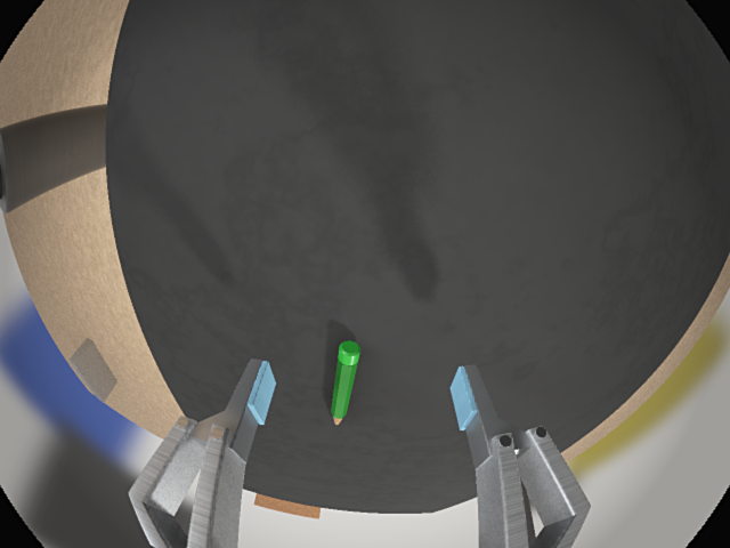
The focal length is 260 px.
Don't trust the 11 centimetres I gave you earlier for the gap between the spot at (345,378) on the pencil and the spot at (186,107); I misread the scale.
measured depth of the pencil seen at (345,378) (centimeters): 13
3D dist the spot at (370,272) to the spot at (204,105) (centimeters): 9
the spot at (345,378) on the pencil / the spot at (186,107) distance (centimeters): 14
